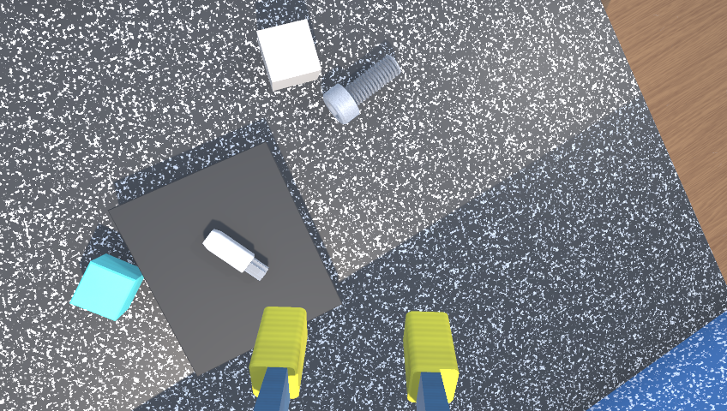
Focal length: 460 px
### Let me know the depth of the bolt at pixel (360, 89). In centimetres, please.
About 38.1 centimeters.

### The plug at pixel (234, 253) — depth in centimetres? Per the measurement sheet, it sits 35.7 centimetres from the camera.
35.7 centimeters.

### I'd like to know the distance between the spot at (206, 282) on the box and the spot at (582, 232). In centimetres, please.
About 35.6 centimeters.

